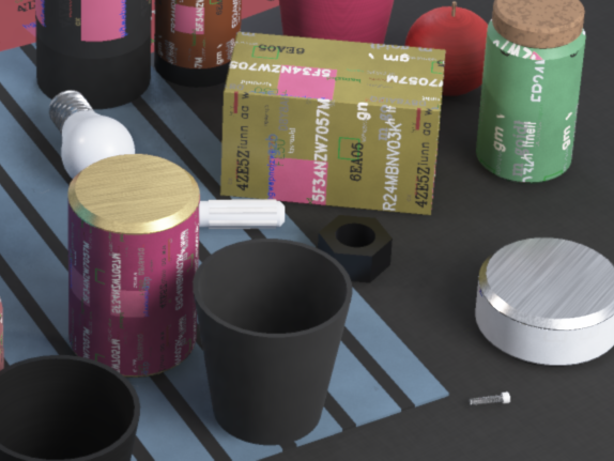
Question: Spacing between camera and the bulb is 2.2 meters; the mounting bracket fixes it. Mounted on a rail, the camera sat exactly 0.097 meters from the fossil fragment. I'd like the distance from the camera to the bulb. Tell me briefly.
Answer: Using the given value, 2.2 meters.

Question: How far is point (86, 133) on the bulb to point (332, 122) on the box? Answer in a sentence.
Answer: I get 0.2 meters.

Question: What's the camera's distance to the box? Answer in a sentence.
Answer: The depth is 2.2 meters.

